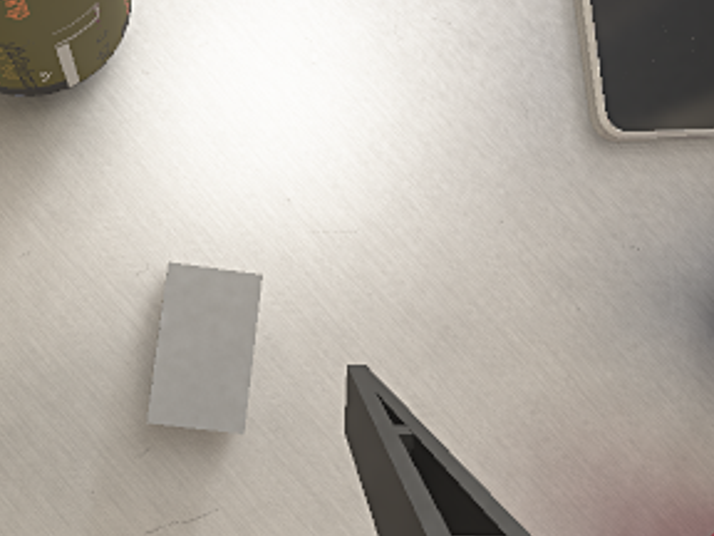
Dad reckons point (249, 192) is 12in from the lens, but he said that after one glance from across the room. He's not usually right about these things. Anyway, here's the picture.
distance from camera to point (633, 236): 11in
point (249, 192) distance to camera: 10in
